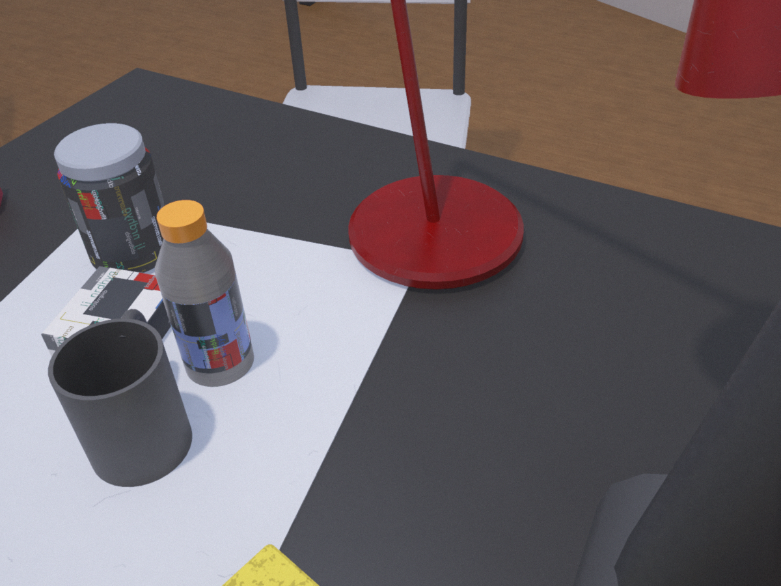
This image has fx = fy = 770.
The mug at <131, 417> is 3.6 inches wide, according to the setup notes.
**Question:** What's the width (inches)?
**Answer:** 3.6

